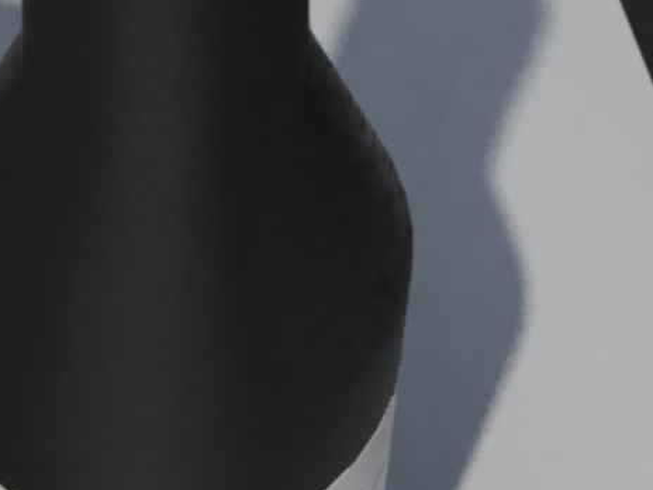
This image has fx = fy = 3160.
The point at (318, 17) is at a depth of 56.8 centimeters.
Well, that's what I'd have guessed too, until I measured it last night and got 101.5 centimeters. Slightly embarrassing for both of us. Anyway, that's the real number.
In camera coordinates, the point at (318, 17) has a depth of 101.5 centimeters.
